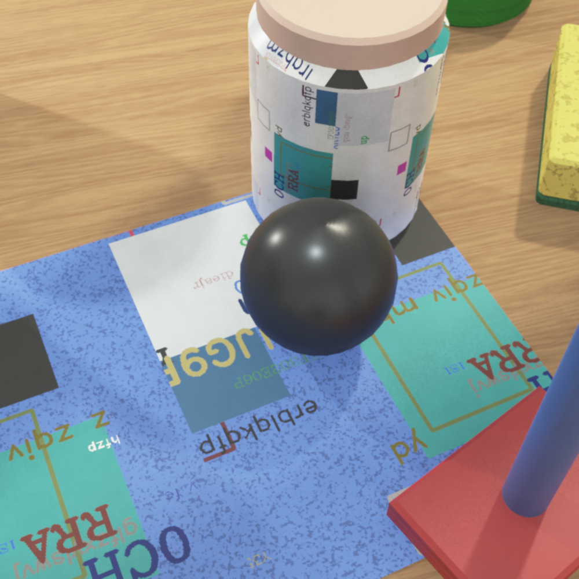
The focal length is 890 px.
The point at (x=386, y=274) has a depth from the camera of 36 centimetres.
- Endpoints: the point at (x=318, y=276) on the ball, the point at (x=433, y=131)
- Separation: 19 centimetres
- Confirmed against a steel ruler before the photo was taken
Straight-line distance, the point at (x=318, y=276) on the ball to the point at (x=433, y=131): 19 centimetres.
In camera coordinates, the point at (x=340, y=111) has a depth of 38 centimetres.
